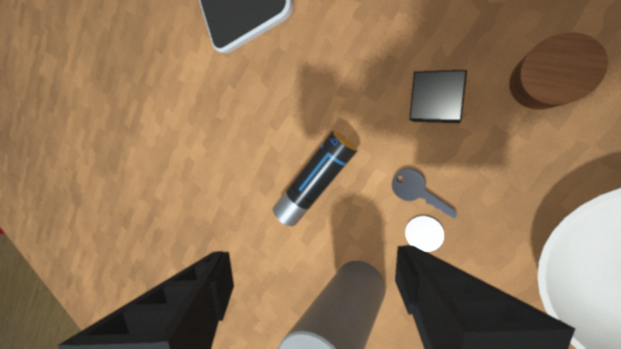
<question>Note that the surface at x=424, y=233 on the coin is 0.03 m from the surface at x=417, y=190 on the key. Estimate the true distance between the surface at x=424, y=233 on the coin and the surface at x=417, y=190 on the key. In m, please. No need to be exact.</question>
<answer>Straight line: 0.03 m.</answer>
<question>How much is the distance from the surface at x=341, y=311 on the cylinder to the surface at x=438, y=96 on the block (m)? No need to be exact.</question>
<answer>I get 0.13 m.</answer>
